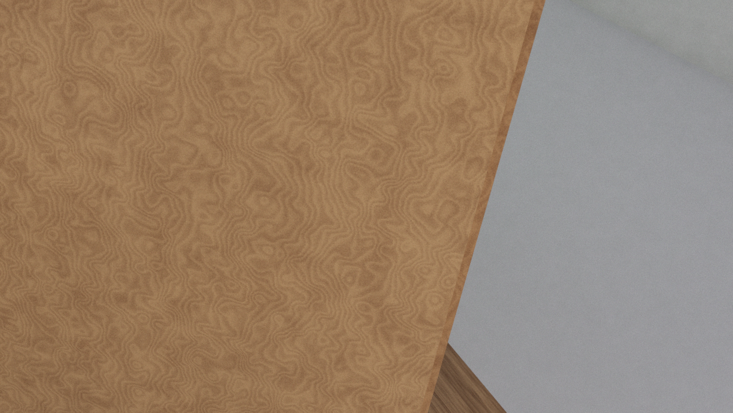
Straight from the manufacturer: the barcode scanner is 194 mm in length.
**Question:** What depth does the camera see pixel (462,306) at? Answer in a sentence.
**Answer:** The depth is 2219 mm.

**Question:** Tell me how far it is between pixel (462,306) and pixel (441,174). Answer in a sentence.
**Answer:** I'd say 1865 mm.

